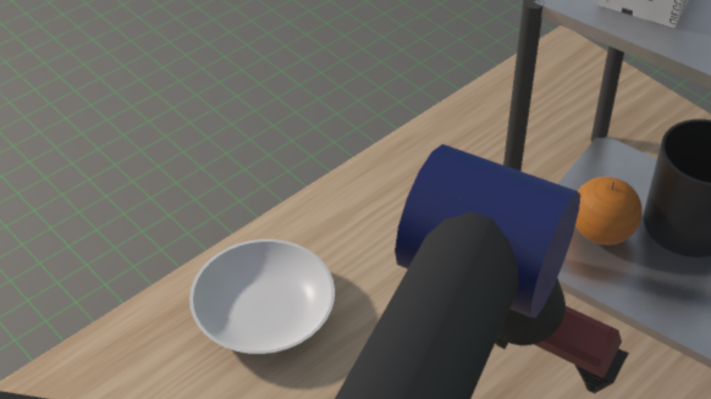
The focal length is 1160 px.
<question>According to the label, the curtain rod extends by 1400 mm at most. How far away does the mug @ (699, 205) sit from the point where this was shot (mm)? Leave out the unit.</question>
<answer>1046</answer>
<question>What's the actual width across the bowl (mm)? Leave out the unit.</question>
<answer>129</answer>
